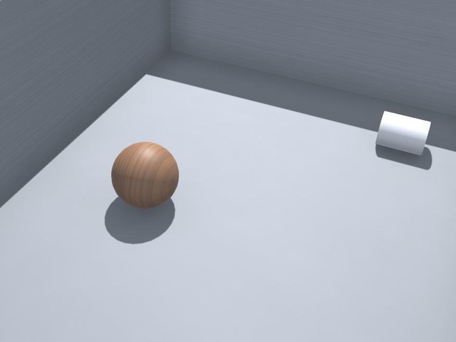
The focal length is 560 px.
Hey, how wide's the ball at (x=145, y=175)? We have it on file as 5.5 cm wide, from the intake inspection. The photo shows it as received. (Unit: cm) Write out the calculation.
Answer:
Actual span = 5.5 cm (given)
No estimate is needed, so the answer is 5.5 cm.
